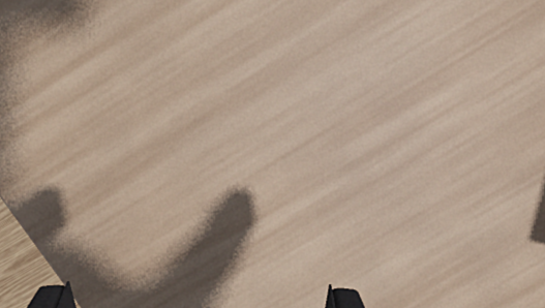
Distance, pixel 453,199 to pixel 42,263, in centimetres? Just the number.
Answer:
97.3
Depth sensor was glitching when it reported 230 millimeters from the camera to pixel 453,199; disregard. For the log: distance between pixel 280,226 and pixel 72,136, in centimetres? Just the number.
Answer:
9.4
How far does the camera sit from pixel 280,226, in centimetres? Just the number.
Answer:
21.2
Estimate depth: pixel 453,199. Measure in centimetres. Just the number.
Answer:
21.5
